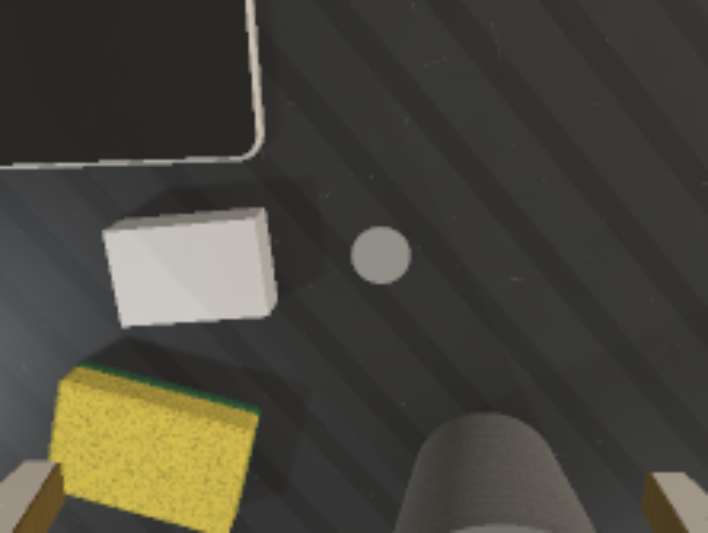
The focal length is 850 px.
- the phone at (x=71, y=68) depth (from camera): 13.3 inches
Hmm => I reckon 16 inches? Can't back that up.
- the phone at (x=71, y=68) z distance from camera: 13.3 inches
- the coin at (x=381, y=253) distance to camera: 14 inches
